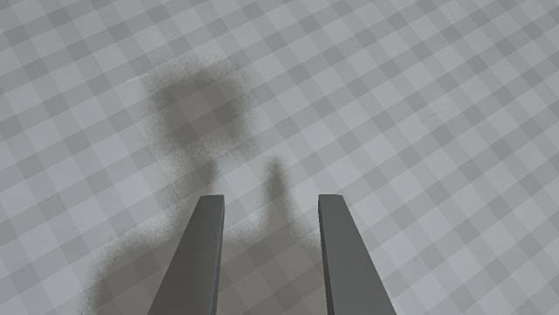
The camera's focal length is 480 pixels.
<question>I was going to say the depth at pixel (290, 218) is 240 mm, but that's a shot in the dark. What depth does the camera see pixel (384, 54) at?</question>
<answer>about 258 mm</answer>
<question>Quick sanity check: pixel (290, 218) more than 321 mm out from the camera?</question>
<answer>no</answer>
